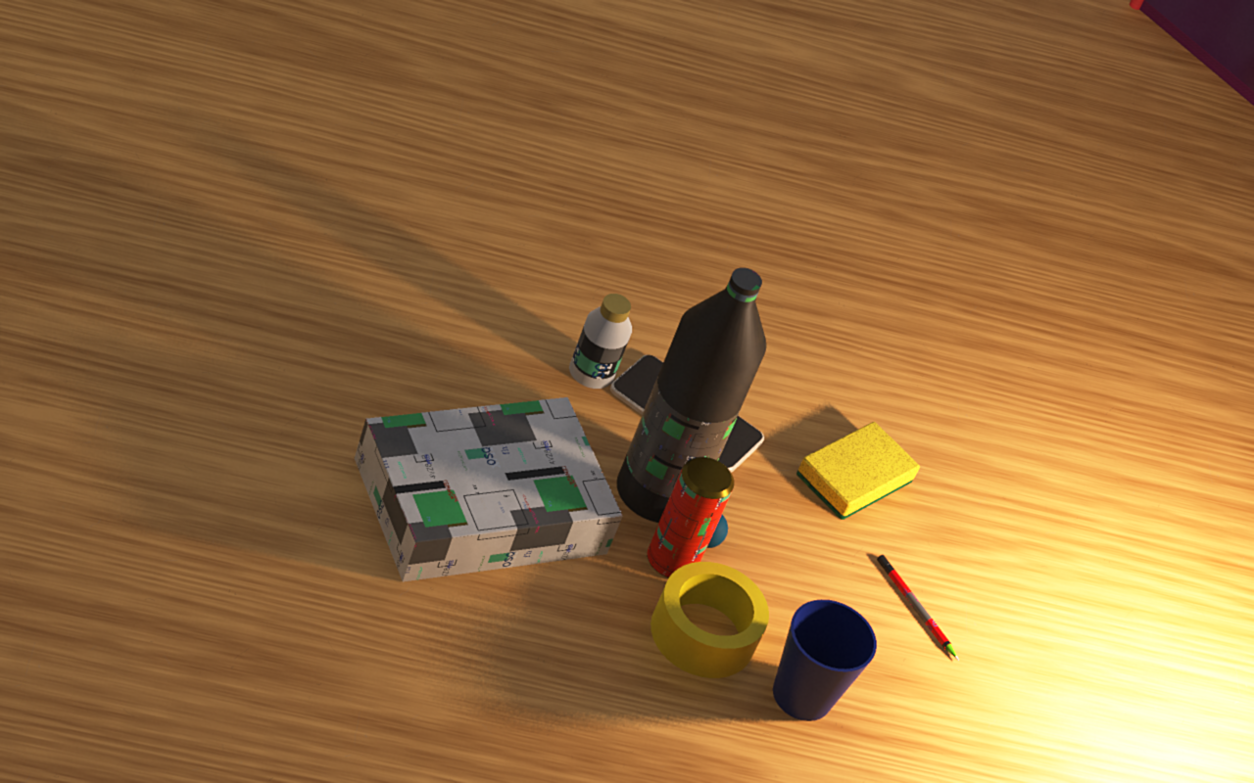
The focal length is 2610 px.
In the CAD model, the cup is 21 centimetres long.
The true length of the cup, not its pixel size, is 21 centimetres.
